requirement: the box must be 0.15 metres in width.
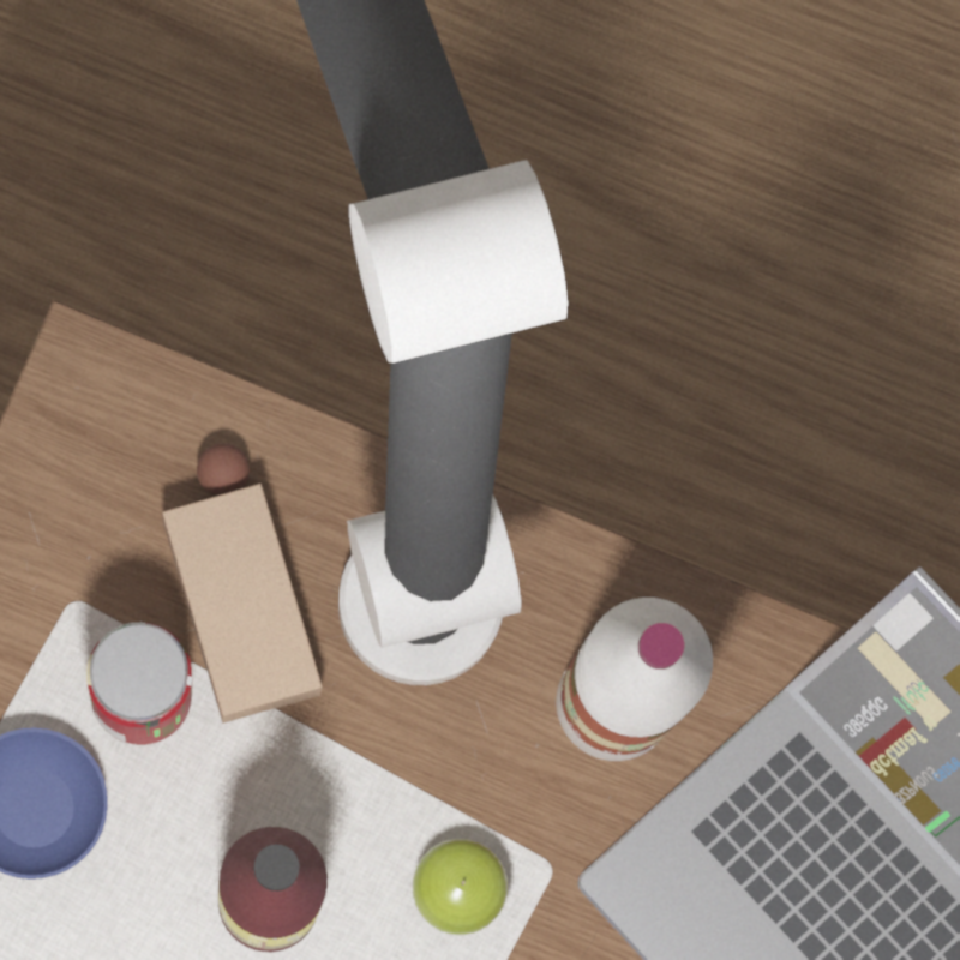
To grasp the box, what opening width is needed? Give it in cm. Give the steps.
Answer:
Distance from the camera: about 297.6 cm
Edges: (191, 618), (292, 588)
Apparent size = sqrt((292 - 191)^2 + (618 - 588)^2) = 105 px
Focal length: about 4030 px
Physical size = distance from the camera * apparent size / focal length = 297.6 * 105 / 4030 = 7.8 cm
